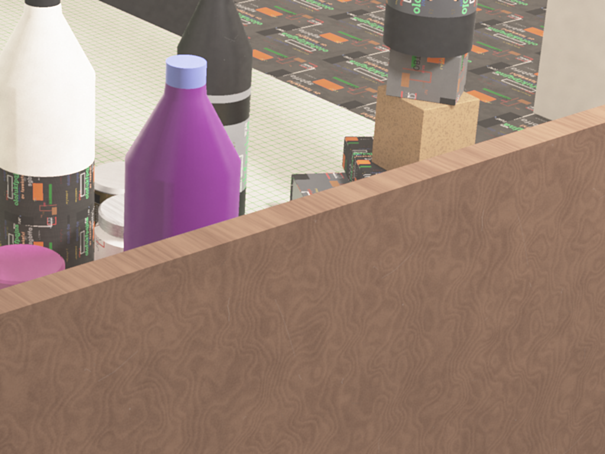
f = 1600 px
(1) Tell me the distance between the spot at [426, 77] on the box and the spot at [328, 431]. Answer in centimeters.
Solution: ~72.1 centimetres.
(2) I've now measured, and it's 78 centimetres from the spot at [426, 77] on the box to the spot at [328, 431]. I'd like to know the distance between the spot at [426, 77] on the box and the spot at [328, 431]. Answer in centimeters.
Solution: 78 centimetres.
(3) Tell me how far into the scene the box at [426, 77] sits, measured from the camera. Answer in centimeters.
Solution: ~167.8 centimetres.
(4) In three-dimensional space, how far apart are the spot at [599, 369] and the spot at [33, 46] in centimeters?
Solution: ~60.2 centimetres.
